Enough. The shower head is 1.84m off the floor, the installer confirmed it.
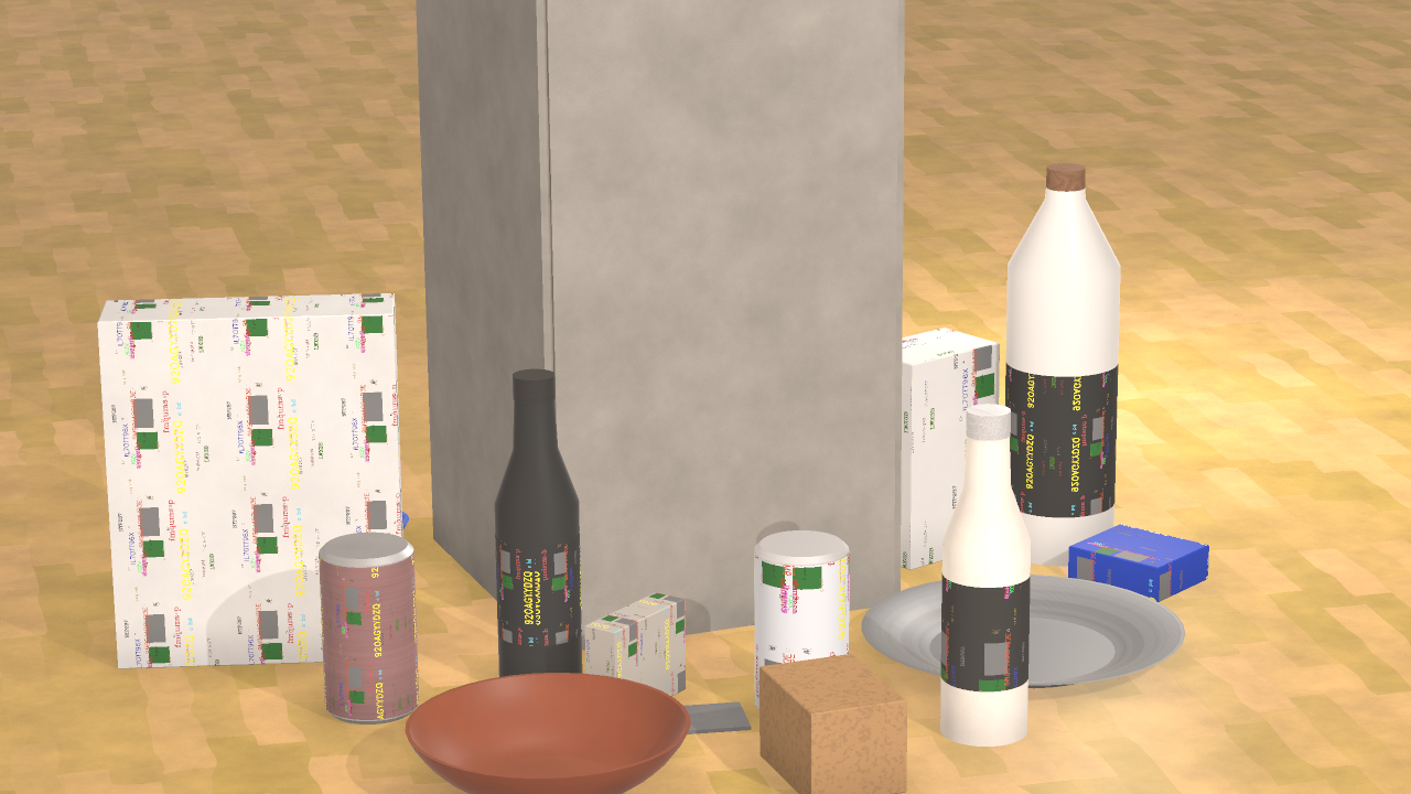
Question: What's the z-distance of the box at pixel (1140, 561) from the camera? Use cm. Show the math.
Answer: Actual span ~ 10.9 cm
Edges: (1069, 546), (1206, 579)
Span in the image = sqrt((1206 - 1069)**2 + (579 - 546)**2) = 141 px
Focal length ~ 3470 px
Distance = focal length * actual span / span in the image = 3470 * 10.9 / 141 = 268.2 cm
